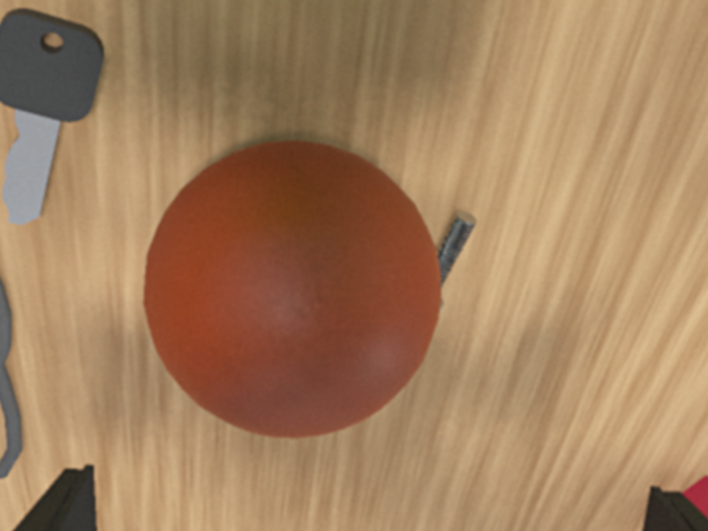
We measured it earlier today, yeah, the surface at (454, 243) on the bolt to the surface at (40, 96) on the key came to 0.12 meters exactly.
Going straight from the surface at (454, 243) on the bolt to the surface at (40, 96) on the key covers 0.12 meters.
